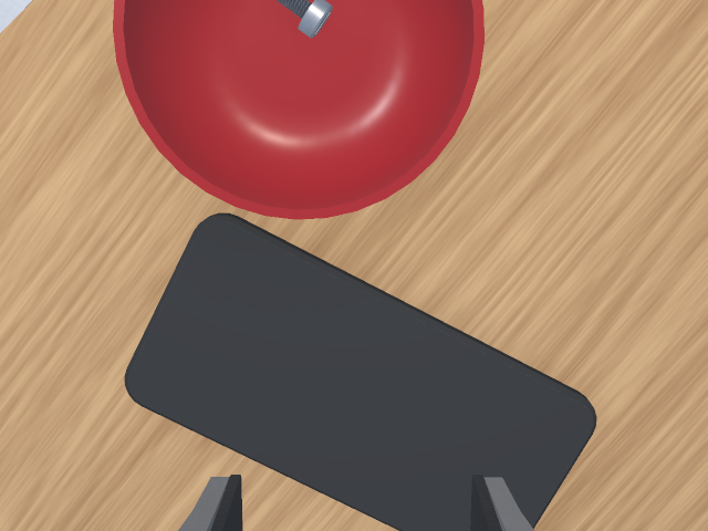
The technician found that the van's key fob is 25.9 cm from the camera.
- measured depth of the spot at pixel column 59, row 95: 24.9 cm
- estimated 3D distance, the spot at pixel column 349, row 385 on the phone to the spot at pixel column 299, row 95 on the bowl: 9.6 cm
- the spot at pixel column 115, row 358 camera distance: 26.6 cm
